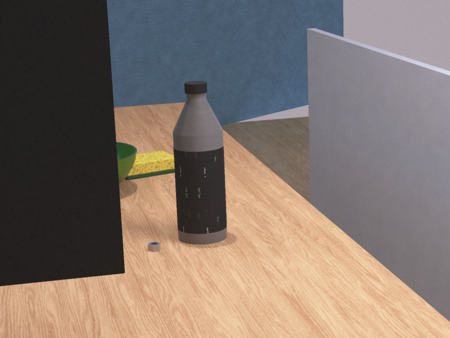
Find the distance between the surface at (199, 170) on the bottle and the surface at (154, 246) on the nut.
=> around 0.4 feet
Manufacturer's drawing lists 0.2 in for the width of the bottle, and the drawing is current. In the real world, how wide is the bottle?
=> 0.2 in can't be right. It looks like about 0.2 feet.
